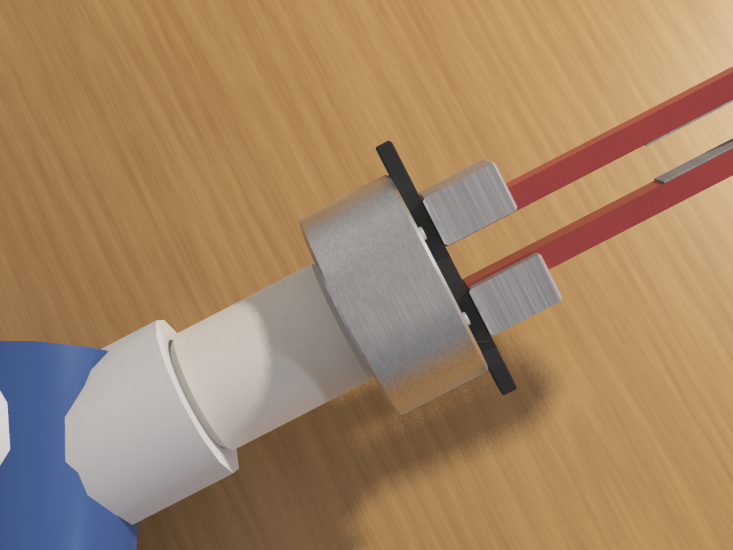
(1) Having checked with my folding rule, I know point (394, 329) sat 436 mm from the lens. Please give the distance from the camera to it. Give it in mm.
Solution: The depth is 436 mm.
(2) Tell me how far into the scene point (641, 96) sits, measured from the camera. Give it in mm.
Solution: The depth is 590 mm.
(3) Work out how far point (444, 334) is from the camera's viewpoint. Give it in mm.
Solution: It's 439 mm away.
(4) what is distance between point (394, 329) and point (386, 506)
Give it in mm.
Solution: 132 mm
